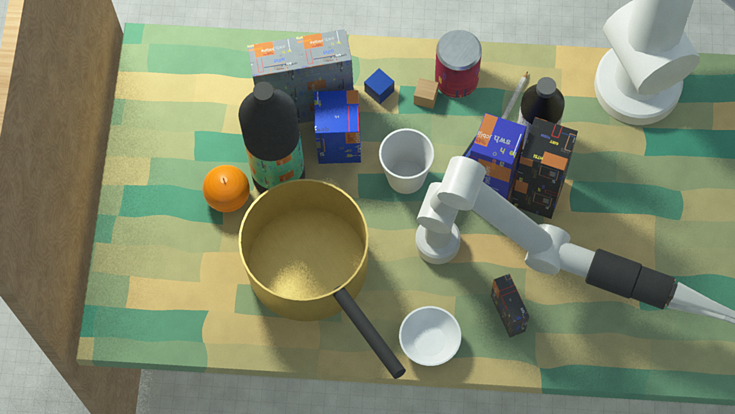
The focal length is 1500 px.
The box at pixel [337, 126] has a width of 0.07 metres.
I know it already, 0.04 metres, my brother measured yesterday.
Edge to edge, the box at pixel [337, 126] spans 0.04 metres.
